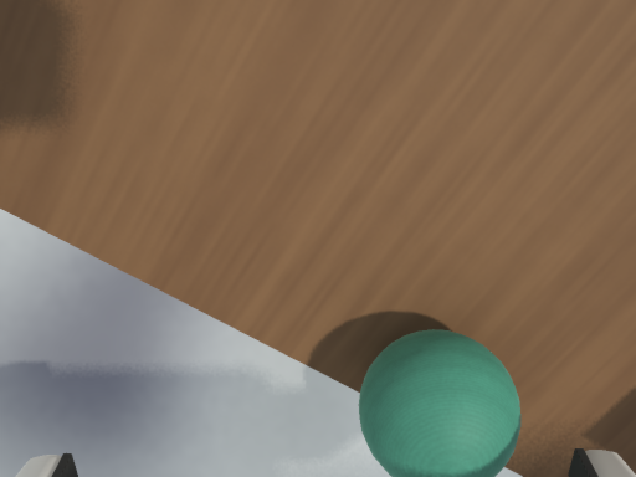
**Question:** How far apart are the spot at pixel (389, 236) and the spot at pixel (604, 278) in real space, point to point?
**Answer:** 6 centimeters.

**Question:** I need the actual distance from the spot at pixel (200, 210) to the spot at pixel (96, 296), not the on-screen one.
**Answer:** 4 centimeters.

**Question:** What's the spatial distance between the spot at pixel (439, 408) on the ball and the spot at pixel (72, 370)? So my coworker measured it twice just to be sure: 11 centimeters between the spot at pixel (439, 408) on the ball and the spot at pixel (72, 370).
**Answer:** 11 centimeters.

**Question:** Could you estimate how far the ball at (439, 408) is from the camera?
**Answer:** 13 centimeters.

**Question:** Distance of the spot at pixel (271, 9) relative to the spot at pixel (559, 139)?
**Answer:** 8 centimeters.

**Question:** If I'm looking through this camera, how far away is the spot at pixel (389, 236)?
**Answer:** 15 centimeters.

